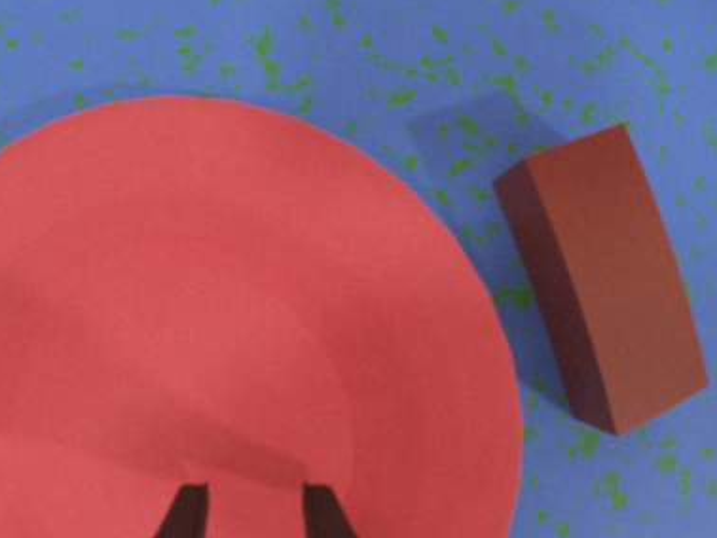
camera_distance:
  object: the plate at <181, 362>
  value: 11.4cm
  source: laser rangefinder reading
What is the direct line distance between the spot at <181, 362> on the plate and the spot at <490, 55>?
10.1cm
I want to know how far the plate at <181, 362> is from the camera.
11.4cm
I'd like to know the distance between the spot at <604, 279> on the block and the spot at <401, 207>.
4.2cm
